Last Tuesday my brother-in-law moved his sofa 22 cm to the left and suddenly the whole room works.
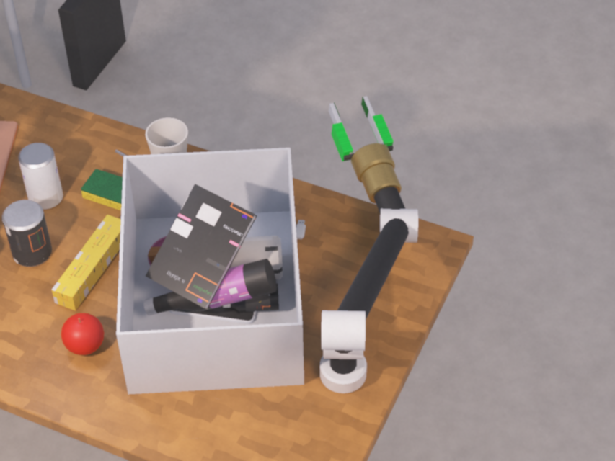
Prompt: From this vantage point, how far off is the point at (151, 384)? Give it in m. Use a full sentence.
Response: The range from the camera to the point at (151, 384) is 2.33 metres.

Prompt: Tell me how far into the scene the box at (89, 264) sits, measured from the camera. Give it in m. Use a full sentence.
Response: The box at (89, 264) has a depth from the camera of 2.48 metres.

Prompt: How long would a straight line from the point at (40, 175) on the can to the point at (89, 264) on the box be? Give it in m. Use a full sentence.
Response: The segment joining the point at (40, 175) on the can and the point at (89, 264) on the box has a length of 0.2 metres.

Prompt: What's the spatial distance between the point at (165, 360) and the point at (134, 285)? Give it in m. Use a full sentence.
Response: A straight line from the point at (165, 360) to the point at (134, 285) would be 0.26 metres long.

